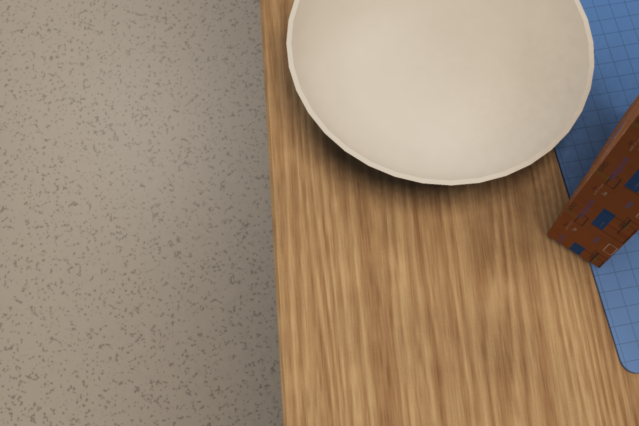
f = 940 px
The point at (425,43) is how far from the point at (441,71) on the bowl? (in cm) Approximately 2 centimetres.
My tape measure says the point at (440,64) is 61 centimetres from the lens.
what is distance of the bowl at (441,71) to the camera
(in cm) Approximately 61 centimetres.
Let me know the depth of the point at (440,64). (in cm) 61 centimetres.
